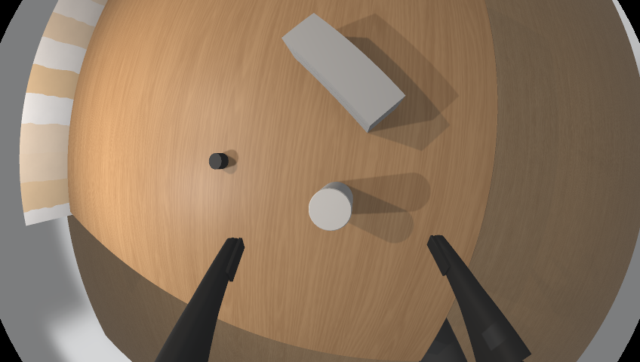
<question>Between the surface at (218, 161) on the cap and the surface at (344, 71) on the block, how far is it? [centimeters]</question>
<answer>16.7 centimeters</answer>
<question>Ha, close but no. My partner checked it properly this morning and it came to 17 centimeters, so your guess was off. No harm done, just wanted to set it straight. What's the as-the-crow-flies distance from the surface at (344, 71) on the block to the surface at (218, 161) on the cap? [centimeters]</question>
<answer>17 centimeters</answer>
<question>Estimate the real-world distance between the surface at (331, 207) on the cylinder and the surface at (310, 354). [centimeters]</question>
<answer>160.6 centimeters</answer>
